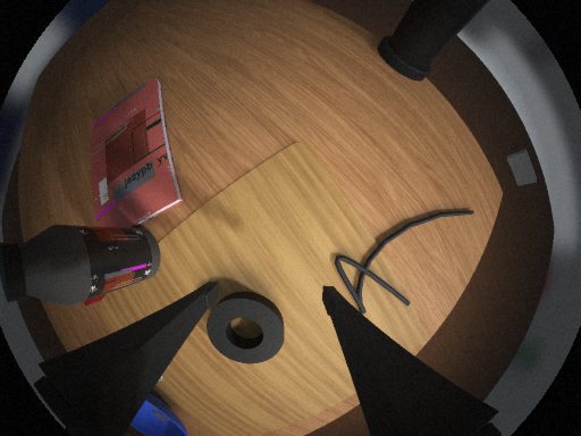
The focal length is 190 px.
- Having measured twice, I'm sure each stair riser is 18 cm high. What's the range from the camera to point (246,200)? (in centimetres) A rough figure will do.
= 16
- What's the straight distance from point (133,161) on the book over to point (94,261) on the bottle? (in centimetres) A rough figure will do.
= 12
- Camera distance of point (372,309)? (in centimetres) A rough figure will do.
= 16
